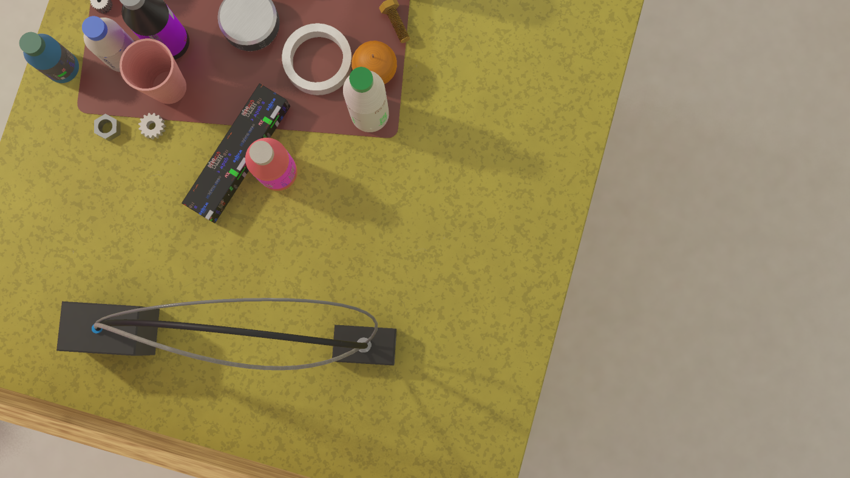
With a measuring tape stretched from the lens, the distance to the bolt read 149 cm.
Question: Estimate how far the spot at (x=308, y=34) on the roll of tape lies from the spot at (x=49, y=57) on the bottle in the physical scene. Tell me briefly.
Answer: I get 41 cm.

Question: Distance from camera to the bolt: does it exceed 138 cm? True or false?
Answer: true

